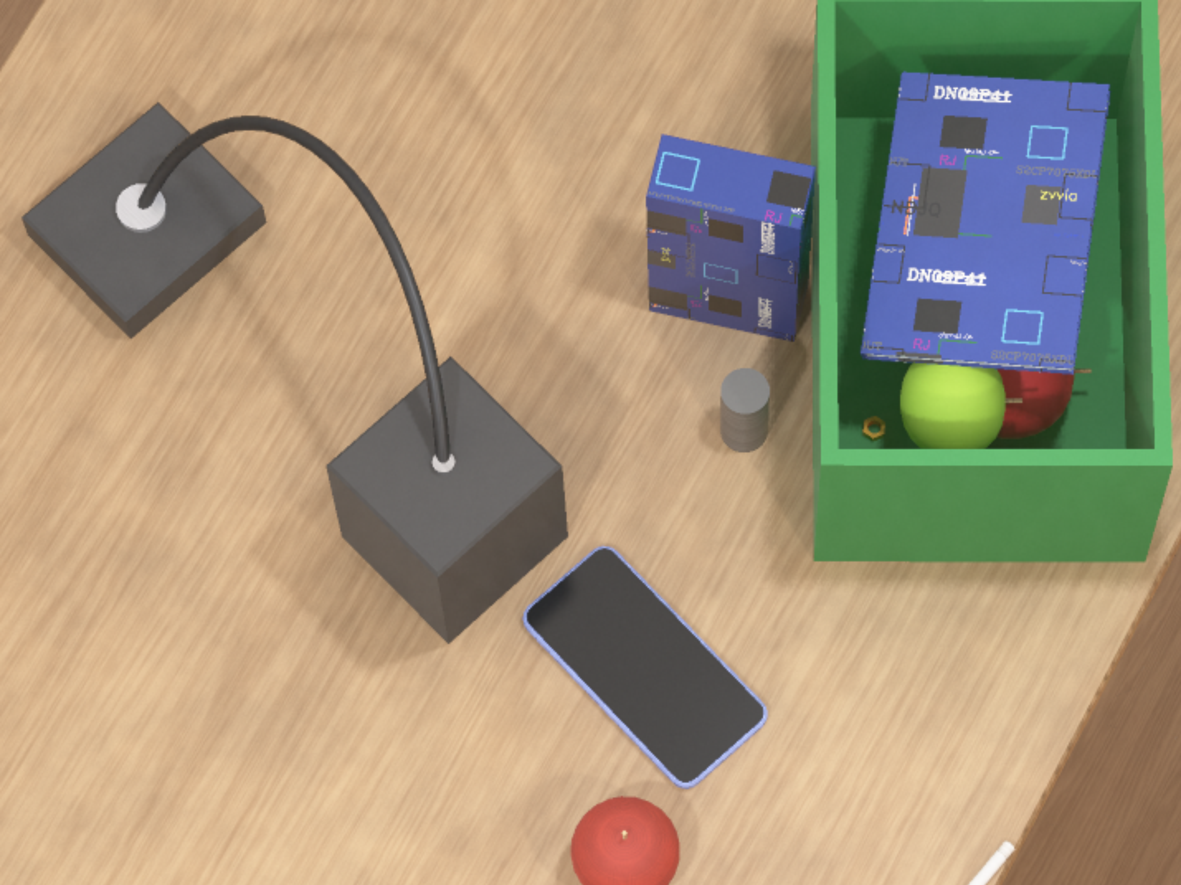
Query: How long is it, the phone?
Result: 0.15 m.
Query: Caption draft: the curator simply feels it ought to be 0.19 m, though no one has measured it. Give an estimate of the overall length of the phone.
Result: 0.15 m, roughly.
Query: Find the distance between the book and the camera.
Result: 2.71 m, roughly.
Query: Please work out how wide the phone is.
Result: I'd put it at 0.07 m.
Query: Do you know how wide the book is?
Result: It measures about 0.12 m.
